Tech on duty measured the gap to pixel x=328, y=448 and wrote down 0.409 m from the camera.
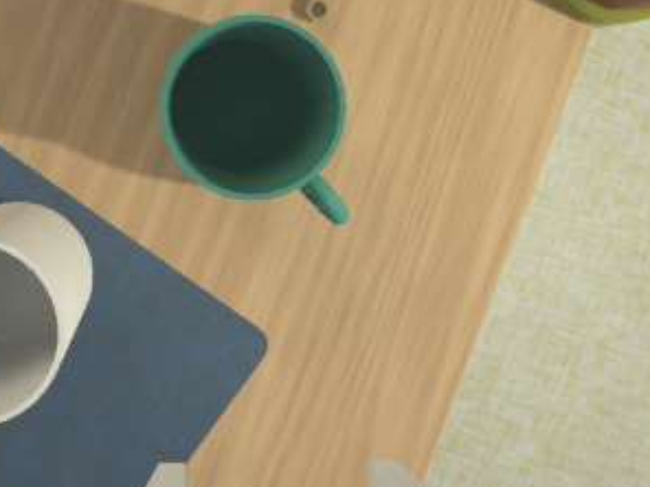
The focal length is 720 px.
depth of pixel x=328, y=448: 0.409 m
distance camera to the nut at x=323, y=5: 0.357 m
